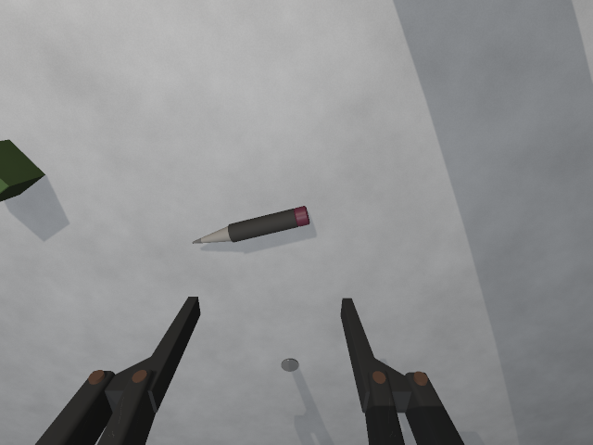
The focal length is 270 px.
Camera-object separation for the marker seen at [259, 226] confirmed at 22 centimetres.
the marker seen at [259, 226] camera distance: 22 centimetres.
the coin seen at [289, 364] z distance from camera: 31 centimetres.
